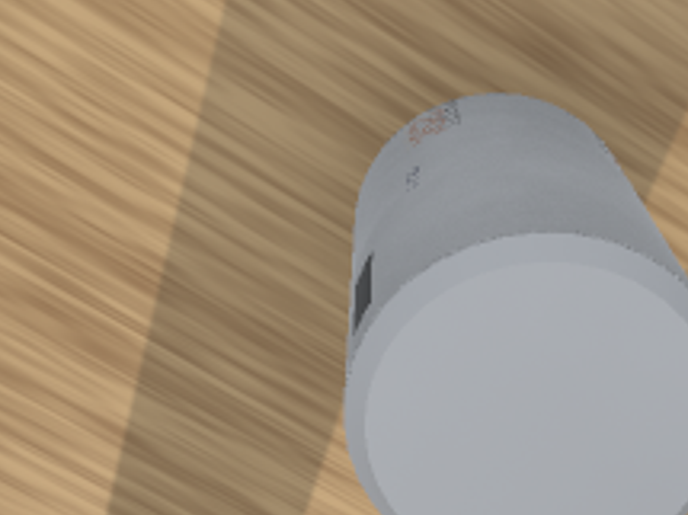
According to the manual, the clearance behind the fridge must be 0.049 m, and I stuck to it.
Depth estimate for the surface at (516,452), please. The depth is 0.23 m.
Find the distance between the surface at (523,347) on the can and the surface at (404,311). I get 0.023 m.
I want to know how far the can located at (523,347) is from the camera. Around 0.222 m.
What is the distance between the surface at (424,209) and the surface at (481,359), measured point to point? ~0.04 m
